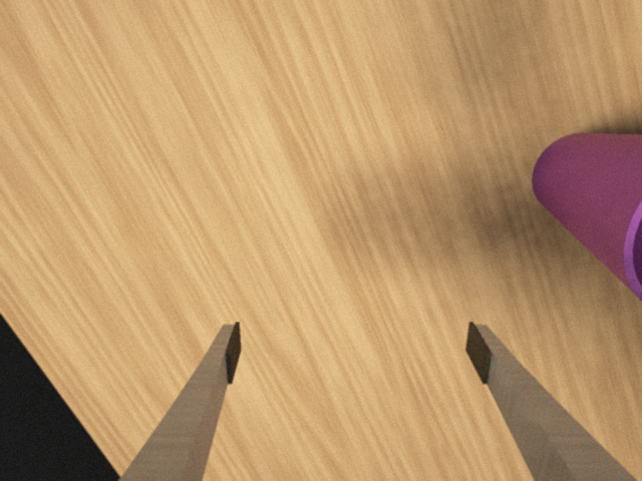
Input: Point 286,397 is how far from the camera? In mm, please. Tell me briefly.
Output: About 318 millimeters.
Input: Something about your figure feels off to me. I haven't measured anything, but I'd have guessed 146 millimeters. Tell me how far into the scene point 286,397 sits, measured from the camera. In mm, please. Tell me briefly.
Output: About 318 millimeters.
